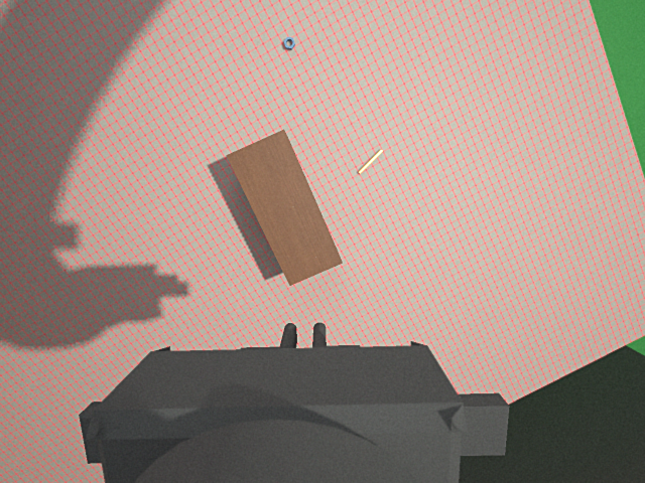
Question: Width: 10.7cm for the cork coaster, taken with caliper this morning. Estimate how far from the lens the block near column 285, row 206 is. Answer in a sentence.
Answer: The distance from the camera to the block near column 285, row 206 is 31.1cm.

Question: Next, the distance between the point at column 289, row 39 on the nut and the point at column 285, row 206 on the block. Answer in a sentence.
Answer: The vector from the point at column 289, row 39 on the nut to the point at column 285, row 206 on the block has a length of 16.4cm.

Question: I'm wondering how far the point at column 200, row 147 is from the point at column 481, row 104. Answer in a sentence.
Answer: Going straight from the point at column 481, row 104 to the point at column 200, row 147 covers 29.4cm.

